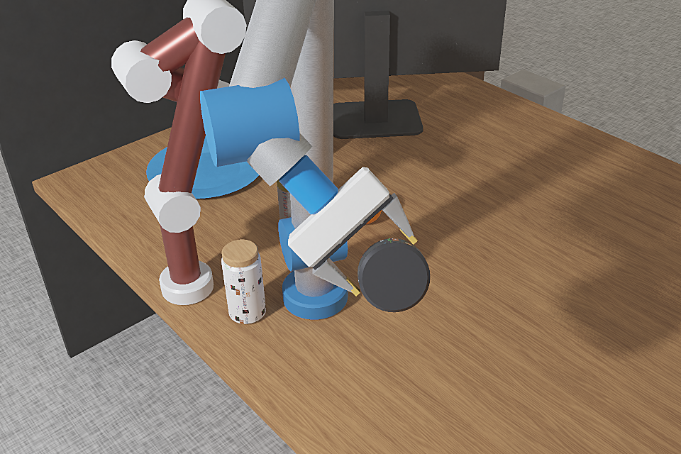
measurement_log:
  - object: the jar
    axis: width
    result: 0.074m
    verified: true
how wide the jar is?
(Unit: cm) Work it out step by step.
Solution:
Physical size ≈ 7.4 cm, as given
Answer: 7.4 cm
